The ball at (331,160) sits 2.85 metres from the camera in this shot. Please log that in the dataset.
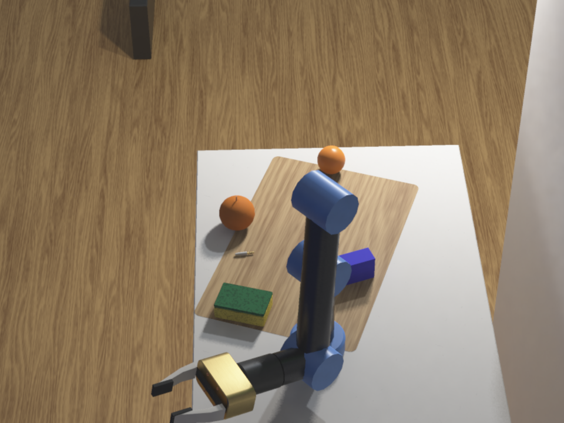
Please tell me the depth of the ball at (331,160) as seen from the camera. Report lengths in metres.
2.85 metres
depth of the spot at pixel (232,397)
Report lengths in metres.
Around 2.29 metres
